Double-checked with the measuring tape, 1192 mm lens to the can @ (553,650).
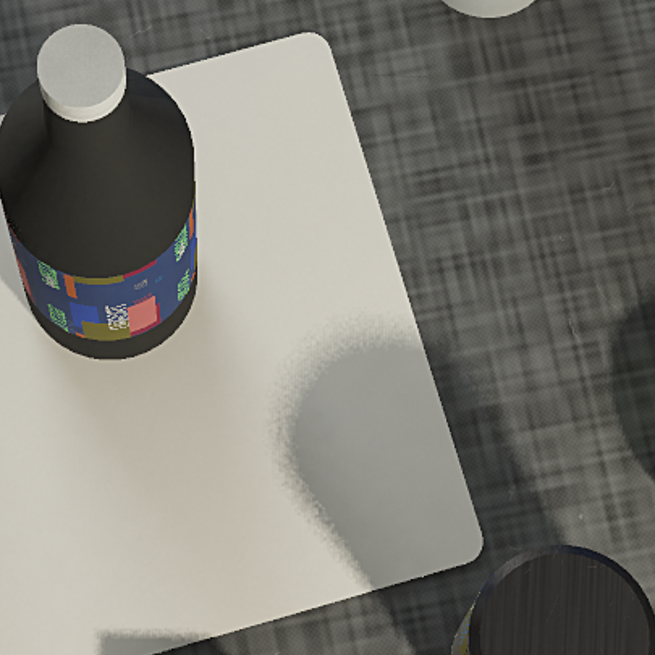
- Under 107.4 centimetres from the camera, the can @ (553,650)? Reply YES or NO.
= NO
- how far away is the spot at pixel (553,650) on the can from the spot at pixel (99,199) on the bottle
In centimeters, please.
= 25.4
